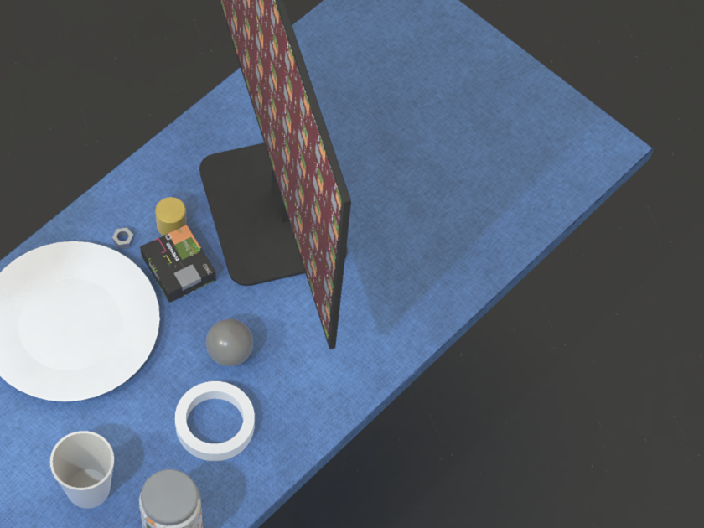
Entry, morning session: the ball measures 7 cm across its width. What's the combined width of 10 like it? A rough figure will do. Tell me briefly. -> Going by the figure you gave, it's 70 cm.
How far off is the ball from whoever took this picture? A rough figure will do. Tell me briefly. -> Depth: 249 cm.
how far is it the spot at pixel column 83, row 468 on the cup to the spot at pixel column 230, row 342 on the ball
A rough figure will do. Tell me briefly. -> Straight line: 29 cm.
